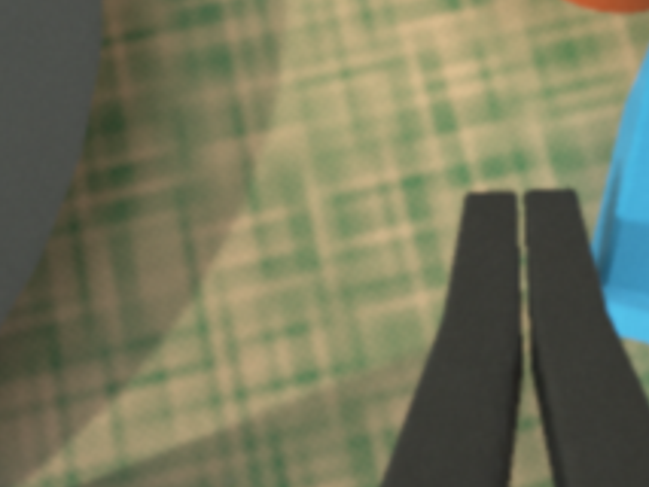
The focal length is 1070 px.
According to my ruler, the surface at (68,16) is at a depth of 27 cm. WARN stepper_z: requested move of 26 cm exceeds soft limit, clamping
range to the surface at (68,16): 27 cm
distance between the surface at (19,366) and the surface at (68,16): 8.5 cm
